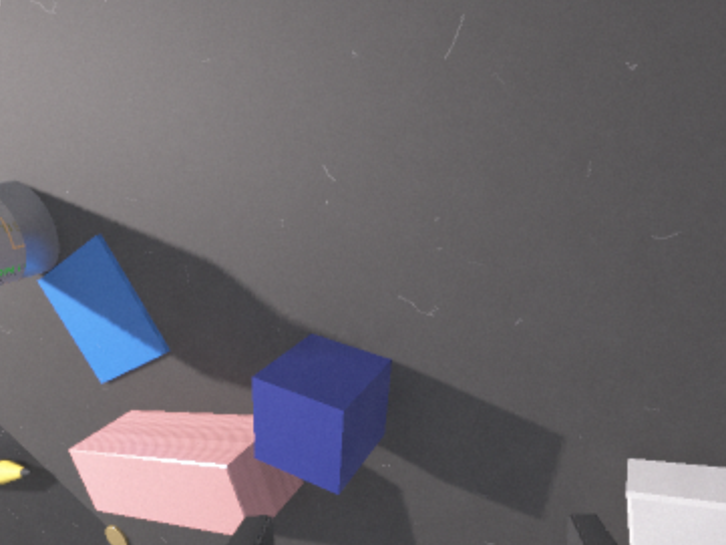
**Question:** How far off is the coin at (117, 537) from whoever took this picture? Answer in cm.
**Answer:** 32.7

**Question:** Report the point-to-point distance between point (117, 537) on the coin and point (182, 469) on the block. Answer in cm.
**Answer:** 16.6

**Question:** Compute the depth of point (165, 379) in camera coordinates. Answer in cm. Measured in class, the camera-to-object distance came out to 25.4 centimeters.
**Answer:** 25.4

